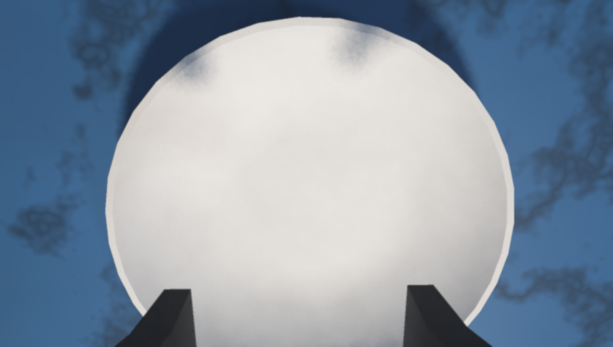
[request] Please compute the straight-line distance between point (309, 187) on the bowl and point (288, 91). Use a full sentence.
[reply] From point (309, 187) on the bowl to point (288, 91) it is 2 inches.
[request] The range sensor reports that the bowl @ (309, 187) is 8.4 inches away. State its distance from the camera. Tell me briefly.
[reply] The depth of the bowl @ (309, 187) is 8.4 inches.
